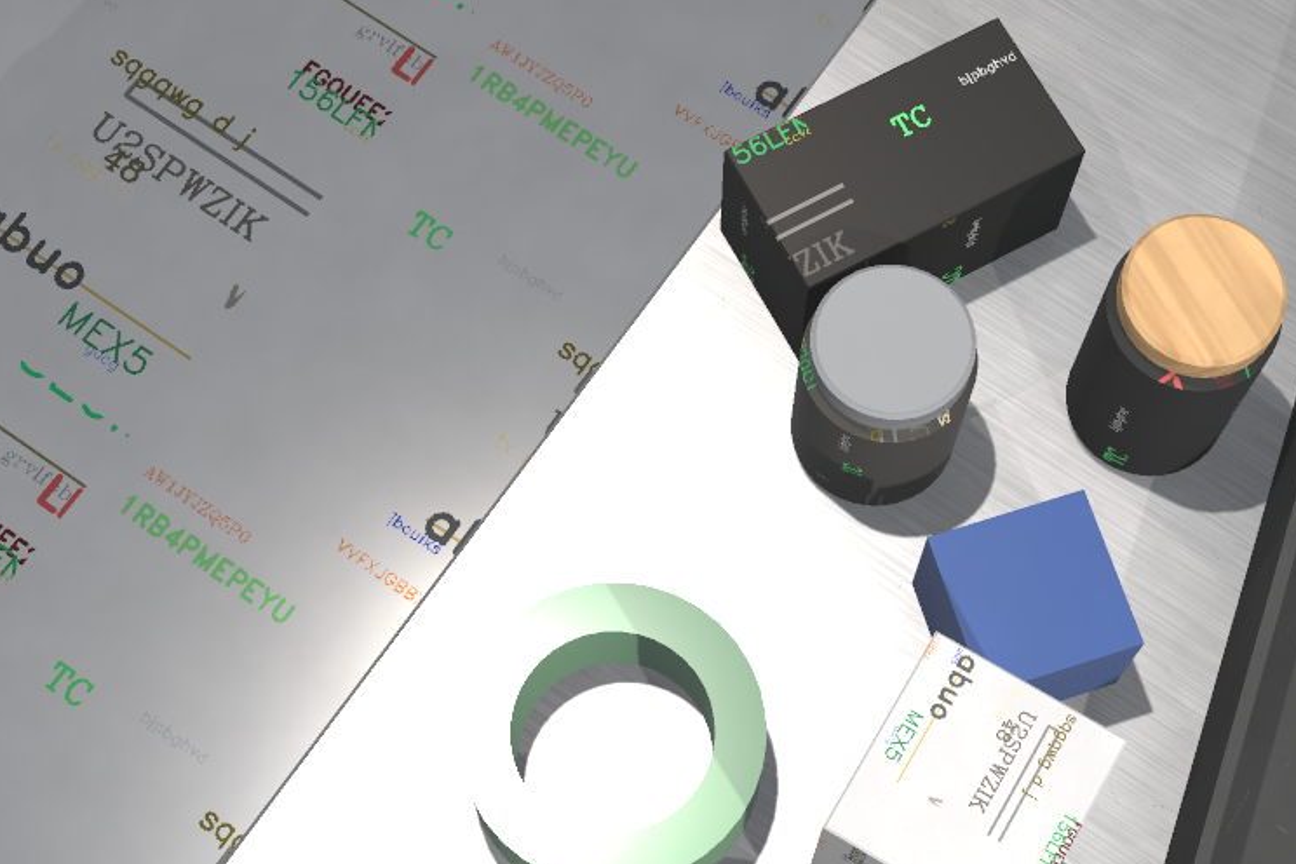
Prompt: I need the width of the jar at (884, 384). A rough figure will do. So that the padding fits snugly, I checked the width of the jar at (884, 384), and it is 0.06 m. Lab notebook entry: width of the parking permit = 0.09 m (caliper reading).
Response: 0.06 m

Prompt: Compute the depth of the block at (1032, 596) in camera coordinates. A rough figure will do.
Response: 0.86 m

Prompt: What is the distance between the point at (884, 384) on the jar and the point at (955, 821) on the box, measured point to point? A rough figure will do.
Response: 0.18 m

